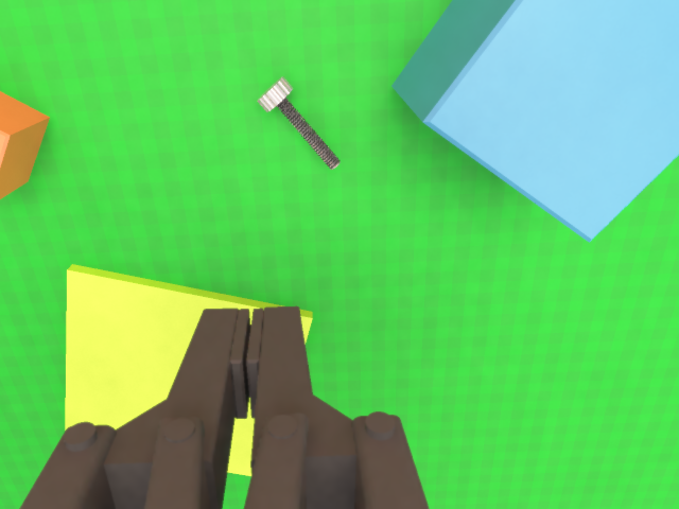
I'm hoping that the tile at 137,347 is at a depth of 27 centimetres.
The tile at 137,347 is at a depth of 21 centimetres.
